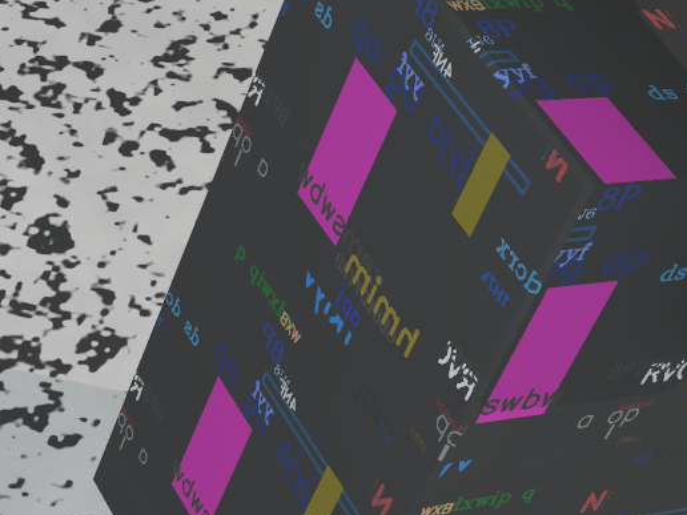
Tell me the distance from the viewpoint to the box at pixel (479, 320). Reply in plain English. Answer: About 28.5 centimetres from the camera.
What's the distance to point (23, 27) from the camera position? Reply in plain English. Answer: 97.3 centimetres or so.
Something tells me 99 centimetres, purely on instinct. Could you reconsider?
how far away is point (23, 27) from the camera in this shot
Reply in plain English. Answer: 97.3 centimetres, roughly.
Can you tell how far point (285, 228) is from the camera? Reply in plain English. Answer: The depth is 31.8 centimetres.
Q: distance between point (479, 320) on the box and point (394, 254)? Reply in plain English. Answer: Somewhere around 1.9 centimetres.
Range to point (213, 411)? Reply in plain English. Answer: Close to 33.8 centimetres.
